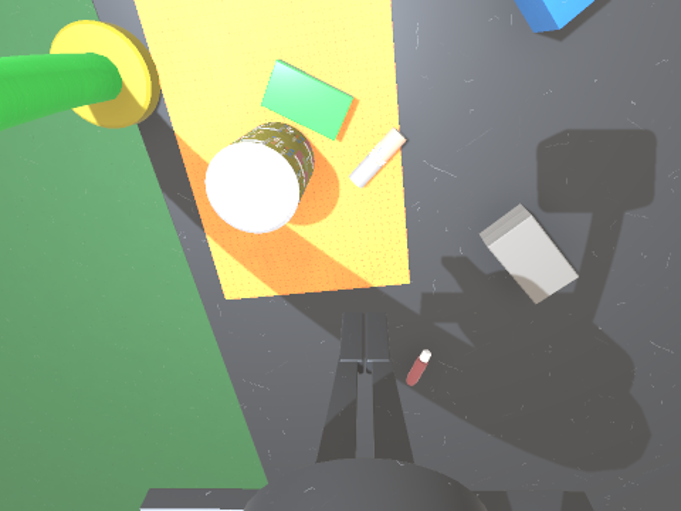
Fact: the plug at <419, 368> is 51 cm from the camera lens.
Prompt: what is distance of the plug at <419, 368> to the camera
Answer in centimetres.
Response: Depth: 51 cm.

